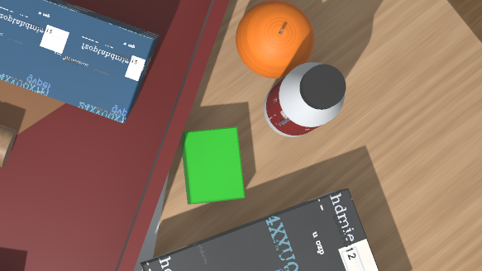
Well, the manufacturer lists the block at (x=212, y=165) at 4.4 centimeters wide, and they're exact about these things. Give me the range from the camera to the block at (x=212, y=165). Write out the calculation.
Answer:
Actual size = 4.4 cm (your figure)
Edge pixels: (183, 168), (241, 162)
Size in pixels = √((241 - 183)² + (168 - 162)²) = 58 px
Focal length ≈ 1200 px
Depth = focal length × actual size / size in pixels = 1200 × 4.4 / 58 = 91.0 cm
